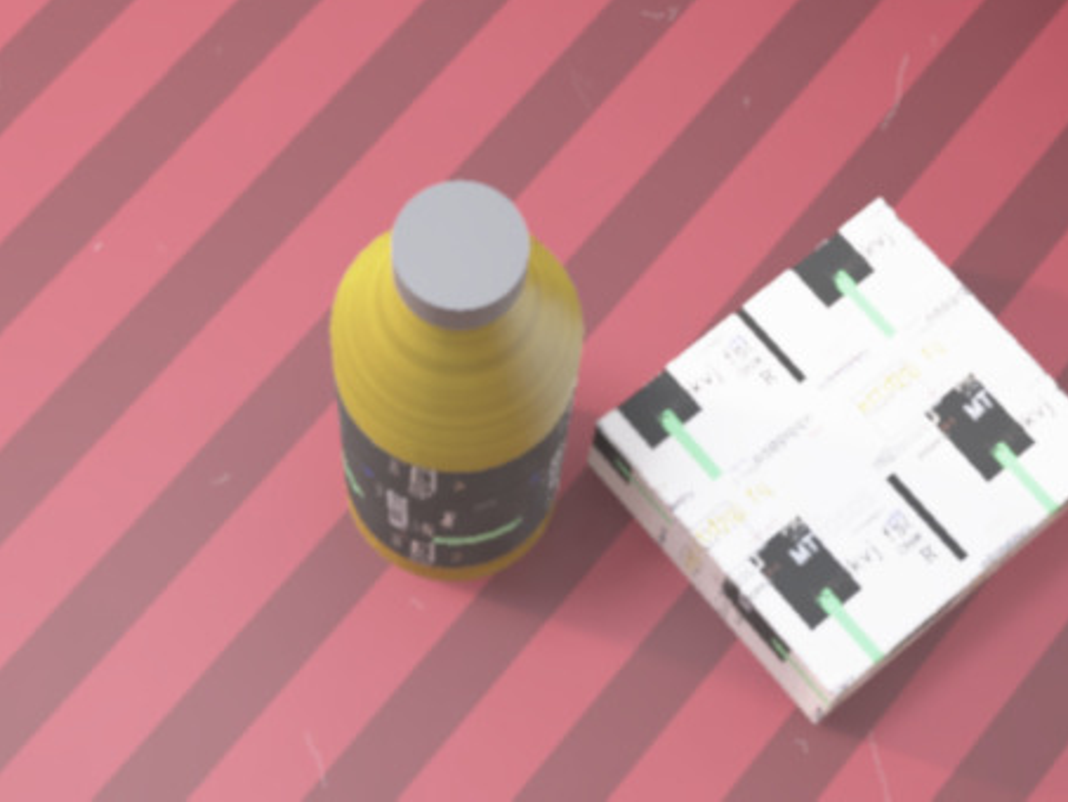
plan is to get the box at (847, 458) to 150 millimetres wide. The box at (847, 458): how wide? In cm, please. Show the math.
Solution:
Distance from the camera ≈ 70.3 cm
Endpoints: (693, 584), (997, 323)
Apparent span = √((997 − 693)² + (584 − 323)²) = 401 px
Focal length ≈ 2580 px
Real span = distance from the camera × apparent span ÷ focal length = 70.3 × 401 ÷ 2580 = 10.9 cm
